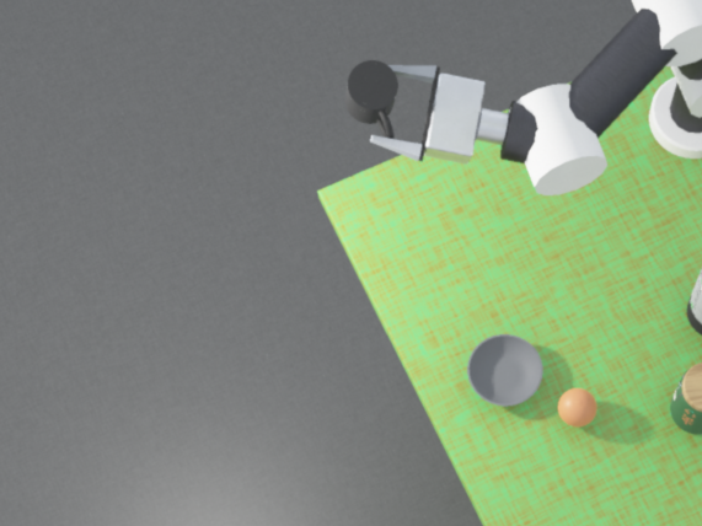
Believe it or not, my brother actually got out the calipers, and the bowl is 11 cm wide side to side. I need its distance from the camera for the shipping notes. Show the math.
Physical size = 11.0 cm (from the question)
Edge pixels: (467, 369), (541, 369)
Apparent size = 541 - 467 = 74 px
Focal length ≈ 1560 px
Depth = focal length × physical size / apparent size = 1560 × 11.0 / 74 = 231.9 cm
